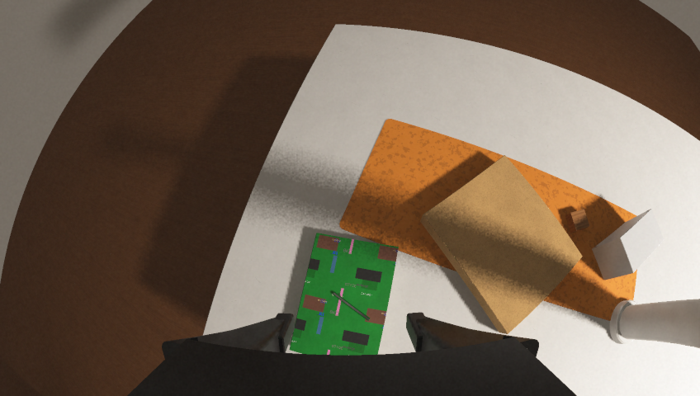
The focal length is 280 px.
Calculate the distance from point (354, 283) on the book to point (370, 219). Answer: About 11.7 cm.
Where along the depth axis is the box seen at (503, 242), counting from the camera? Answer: About 40.1 cm.
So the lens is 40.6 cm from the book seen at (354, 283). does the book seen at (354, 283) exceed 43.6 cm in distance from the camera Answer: No.
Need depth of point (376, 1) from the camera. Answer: About 169.4 cm.
